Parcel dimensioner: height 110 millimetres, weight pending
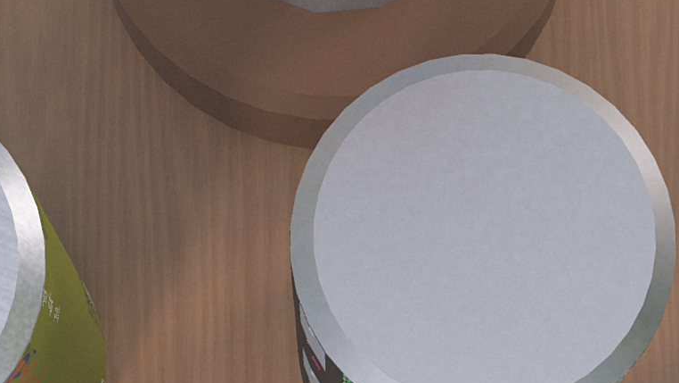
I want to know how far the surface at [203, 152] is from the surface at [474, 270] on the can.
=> Around 142 millimetres.
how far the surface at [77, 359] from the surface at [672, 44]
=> Around 160 millimetres.
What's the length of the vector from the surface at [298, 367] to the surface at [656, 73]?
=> Around 104 millimetres.
